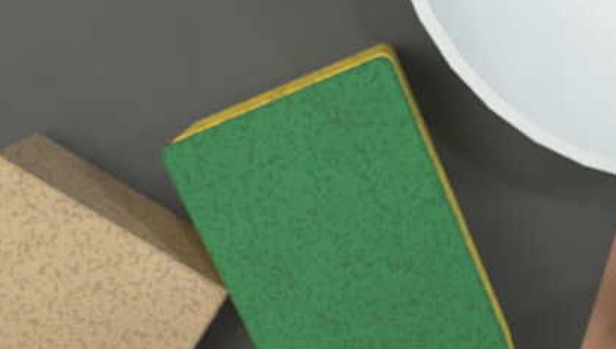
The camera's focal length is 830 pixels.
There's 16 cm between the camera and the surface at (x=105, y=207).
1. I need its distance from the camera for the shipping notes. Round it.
16 cm
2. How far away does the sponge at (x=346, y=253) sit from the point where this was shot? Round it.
around 15 cm
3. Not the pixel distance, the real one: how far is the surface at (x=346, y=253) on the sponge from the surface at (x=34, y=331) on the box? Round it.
around 6 cm
